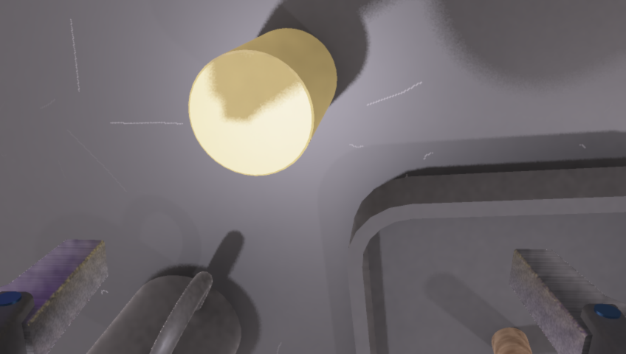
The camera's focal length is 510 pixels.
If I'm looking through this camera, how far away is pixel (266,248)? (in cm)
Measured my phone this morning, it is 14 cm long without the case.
30.6 cm
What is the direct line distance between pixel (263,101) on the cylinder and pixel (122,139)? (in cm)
13.5 cm
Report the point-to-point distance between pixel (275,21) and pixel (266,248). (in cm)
13.1 cm
